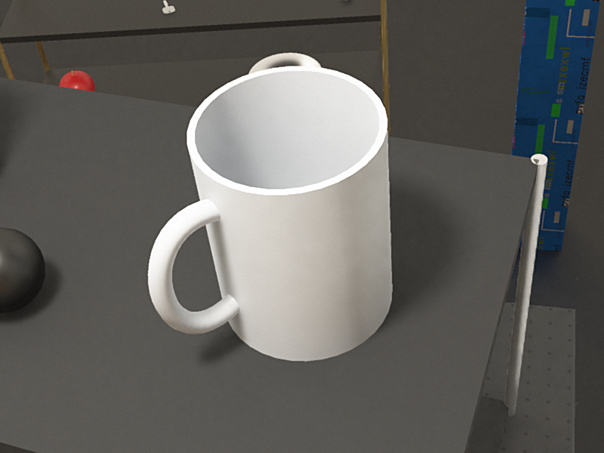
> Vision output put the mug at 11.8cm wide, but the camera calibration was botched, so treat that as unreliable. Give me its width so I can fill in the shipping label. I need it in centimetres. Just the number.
9.1
